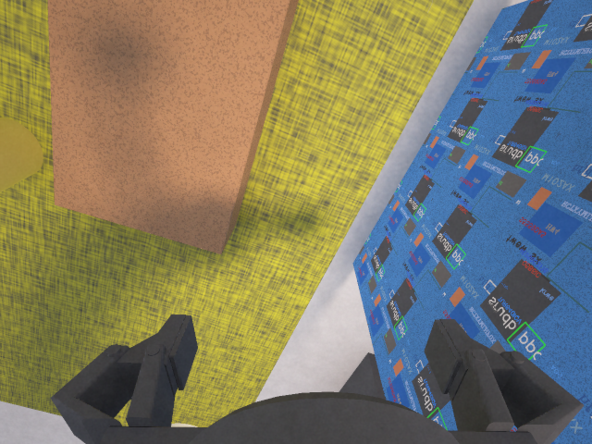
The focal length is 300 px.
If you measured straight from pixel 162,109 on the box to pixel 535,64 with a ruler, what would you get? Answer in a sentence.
Measured in 3D, the distance from pixel 162,109 on the box to pixel 535,64 is 758 millimeters.
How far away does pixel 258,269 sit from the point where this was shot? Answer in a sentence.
The z-distance from the camera to pixel 258,269 is 305 millimeters.
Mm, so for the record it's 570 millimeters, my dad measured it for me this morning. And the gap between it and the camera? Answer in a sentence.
In camera coordinates, pixel 258,269 has a depth of 570 millimeters.
